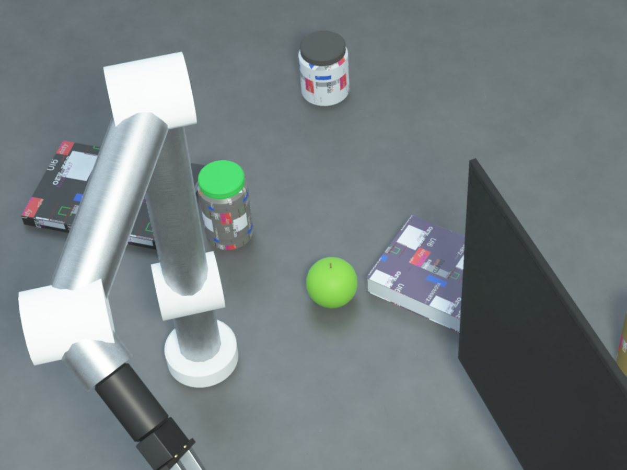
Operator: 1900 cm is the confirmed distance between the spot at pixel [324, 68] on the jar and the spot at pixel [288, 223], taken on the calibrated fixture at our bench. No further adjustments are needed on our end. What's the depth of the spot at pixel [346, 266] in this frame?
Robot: 187 cm
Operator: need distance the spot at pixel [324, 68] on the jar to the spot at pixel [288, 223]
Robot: About 28 cm, going by the photo. Is 1900 cm a typo?
